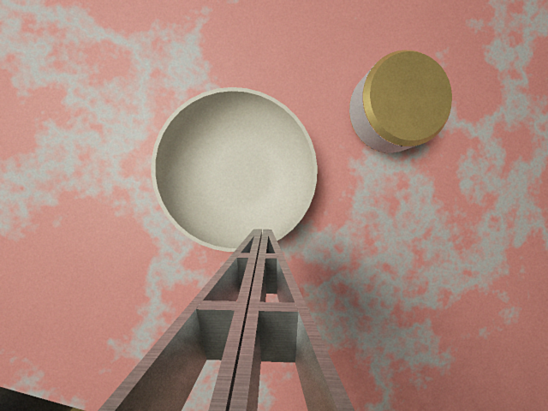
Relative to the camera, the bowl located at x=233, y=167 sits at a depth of 7.9 inches.
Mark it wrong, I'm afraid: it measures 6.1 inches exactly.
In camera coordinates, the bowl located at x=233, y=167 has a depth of 6.1 inches.
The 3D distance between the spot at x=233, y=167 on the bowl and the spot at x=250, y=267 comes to 4.1 inches.
